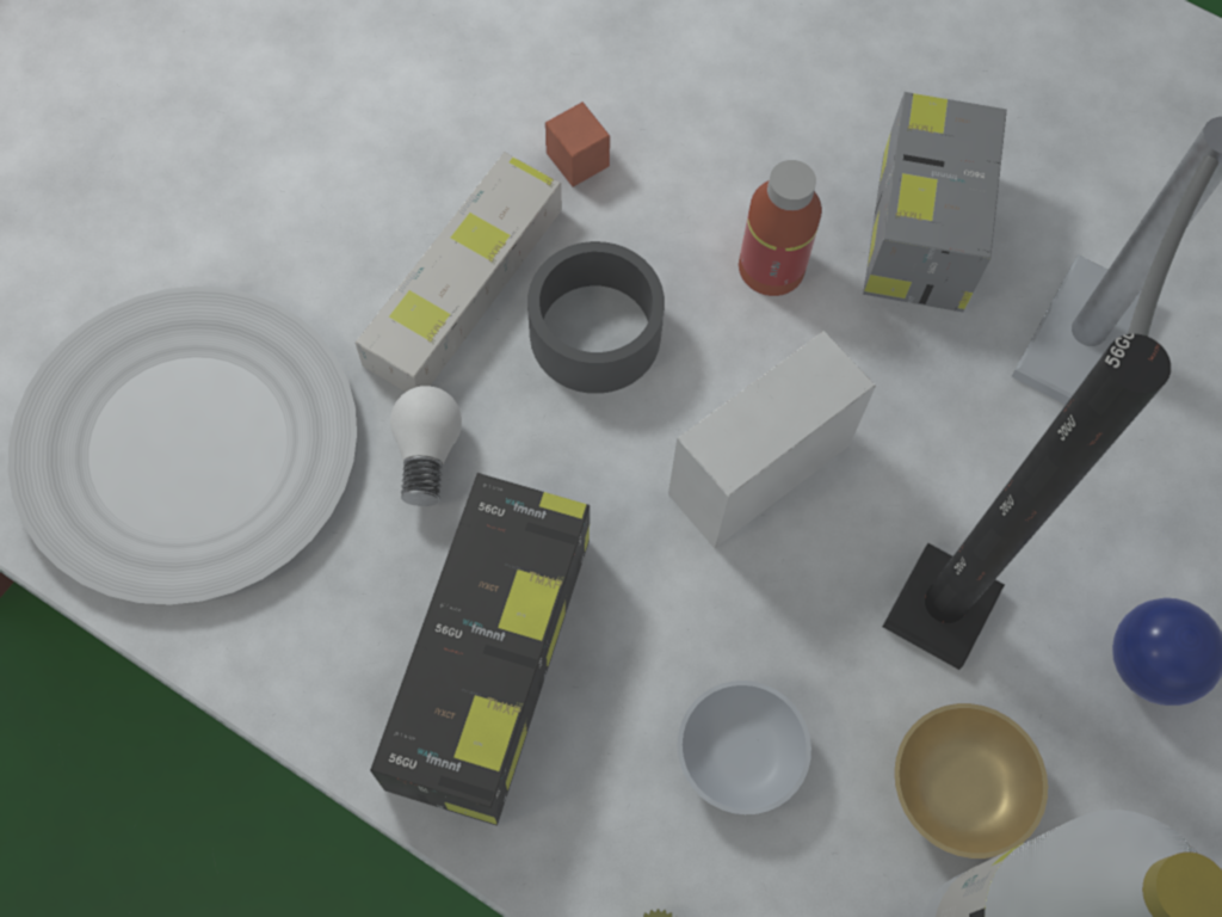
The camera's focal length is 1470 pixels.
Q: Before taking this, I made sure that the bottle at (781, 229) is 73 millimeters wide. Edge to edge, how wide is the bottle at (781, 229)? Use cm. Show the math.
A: Physical size ≈ 7.3 cm, as given
No estimate is needed, so the answer is 7.3 cm.
